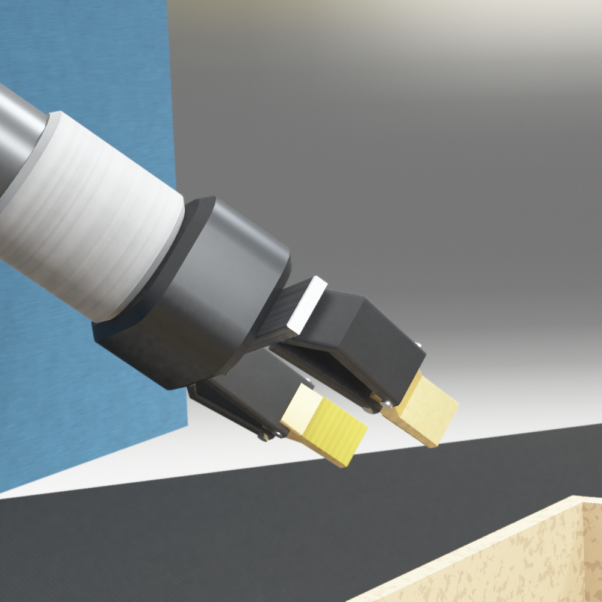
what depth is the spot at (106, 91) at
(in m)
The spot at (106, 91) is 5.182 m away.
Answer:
5.182 m
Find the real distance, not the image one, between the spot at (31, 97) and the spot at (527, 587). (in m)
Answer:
4.246 m
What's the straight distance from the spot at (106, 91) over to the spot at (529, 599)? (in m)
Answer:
4.48 m
